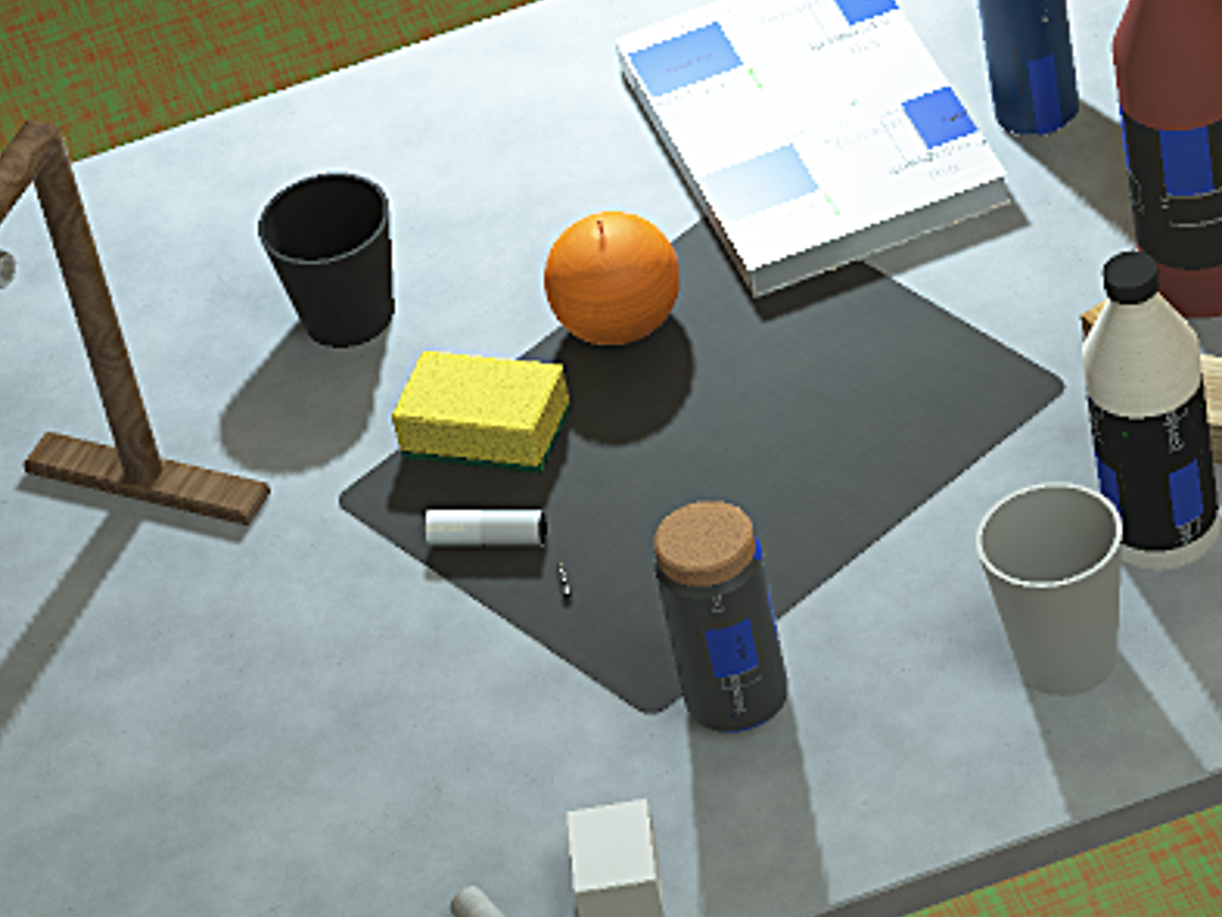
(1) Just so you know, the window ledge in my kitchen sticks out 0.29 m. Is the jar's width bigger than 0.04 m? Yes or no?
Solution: Yes
